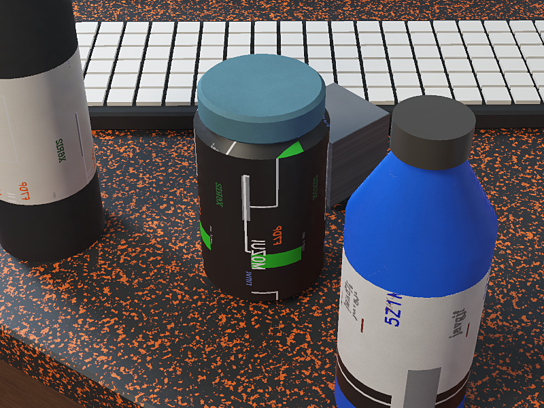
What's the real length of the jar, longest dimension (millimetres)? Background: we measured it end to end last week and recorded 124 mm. Using the given value, 124 mm.
